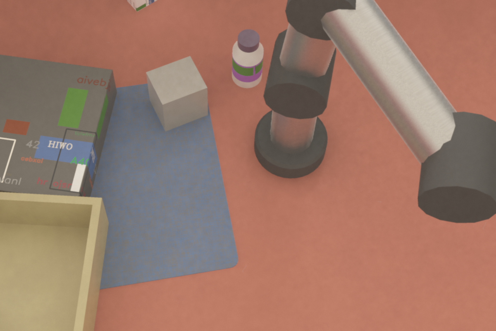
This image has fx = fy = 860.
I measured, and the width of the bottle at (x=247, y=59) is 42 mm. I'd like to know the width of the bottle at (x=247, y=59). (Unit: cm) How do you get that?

Actual size: about 4.2 cm (from the question)
No estimate is needed, so the answer is 4.2 cm.
